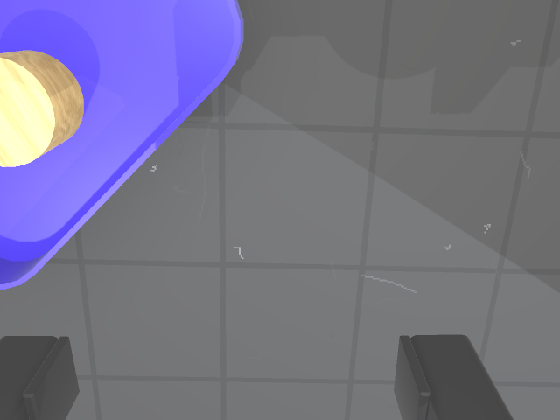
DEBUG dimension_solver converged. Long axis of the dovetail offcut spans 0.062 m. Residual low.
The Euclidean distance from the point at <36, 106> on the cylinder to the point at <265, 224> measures 0.09 m.
